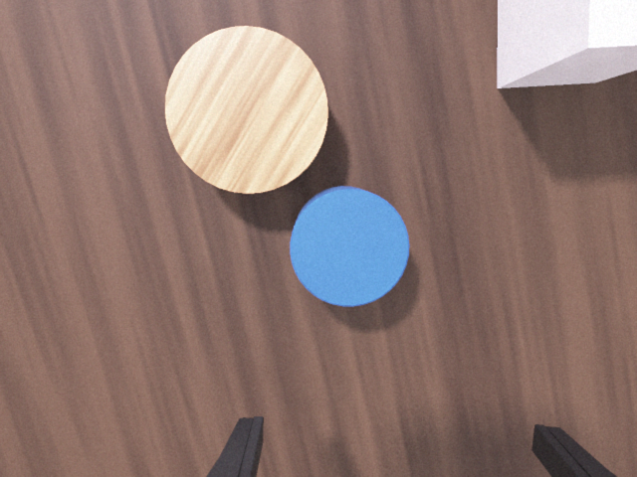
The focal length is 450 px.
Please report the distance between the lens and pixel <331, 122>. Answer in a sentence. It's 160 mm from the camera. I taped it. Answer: Pixel <331, 122> sits 160 mm from the camera.
